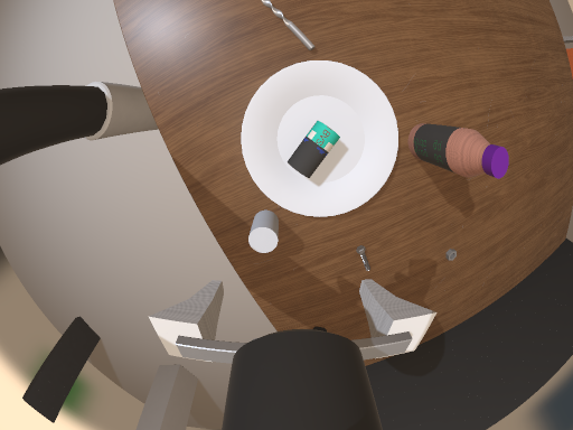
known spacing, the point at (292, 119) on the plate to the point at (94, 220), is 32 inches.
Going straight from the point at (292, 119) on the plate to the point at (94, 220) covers 32 inches.
